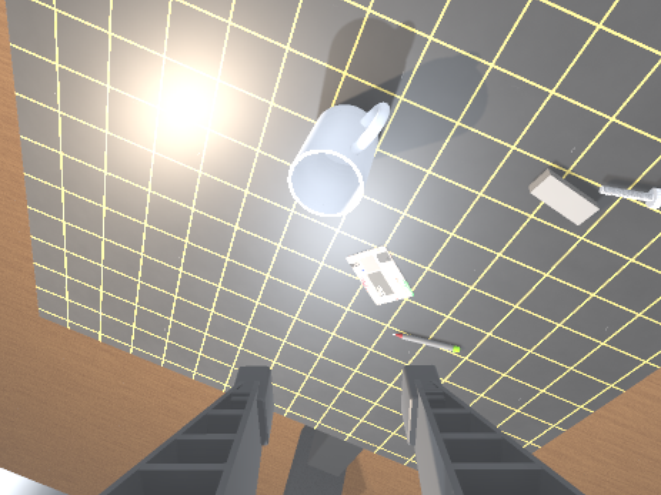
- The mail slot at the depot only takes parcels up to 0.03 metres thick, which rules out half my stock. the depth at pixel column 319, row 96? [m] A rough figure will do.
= 0.46
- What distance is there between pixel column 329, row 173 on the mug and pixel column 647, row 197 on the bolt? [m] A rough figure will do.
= 0.3
